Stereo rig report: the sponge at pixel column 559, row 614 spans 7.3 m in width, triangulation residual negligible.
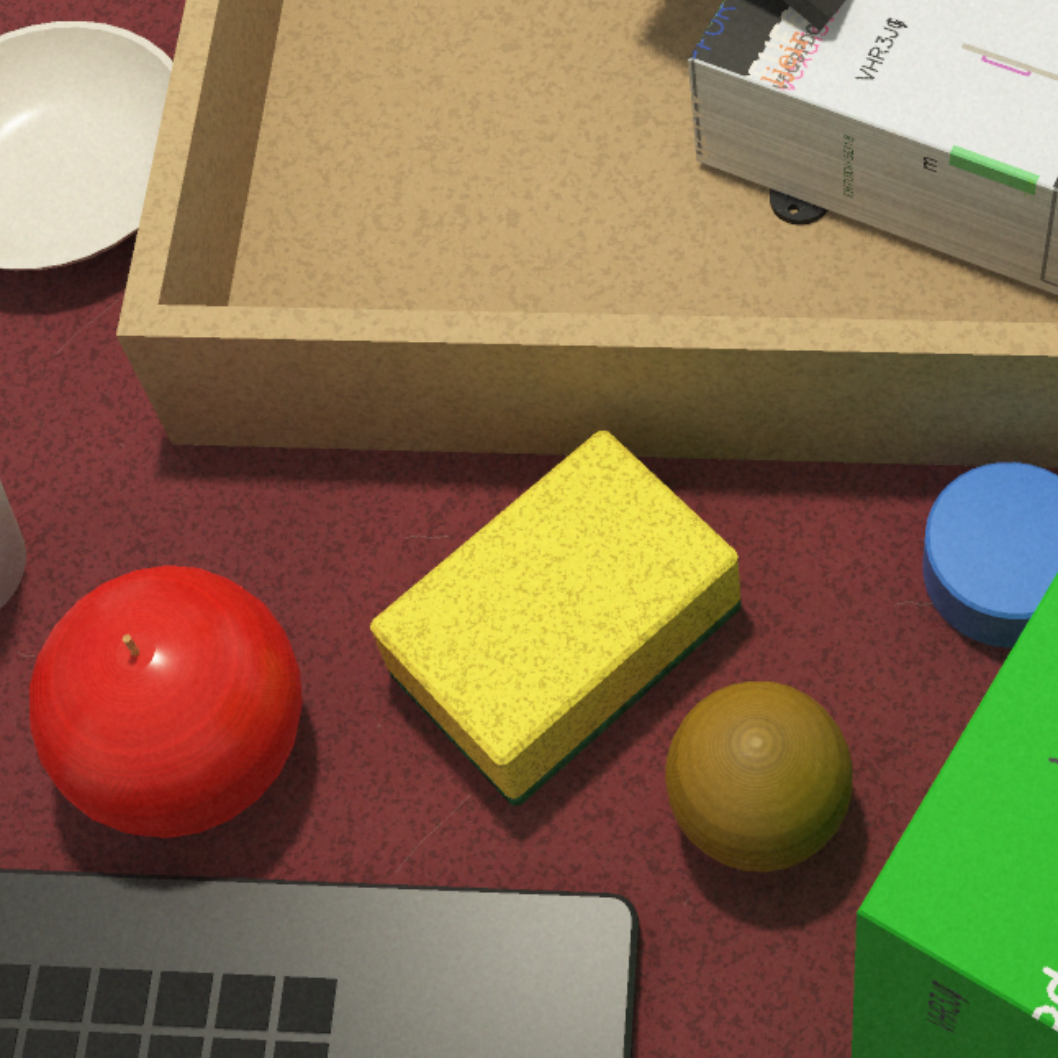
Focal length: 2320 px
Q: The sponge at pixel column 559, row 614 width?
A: 7.3 m can't be right. It looks like about 7.3 cm.
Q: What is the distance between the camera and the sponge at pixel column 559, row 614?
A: 72.3 cm
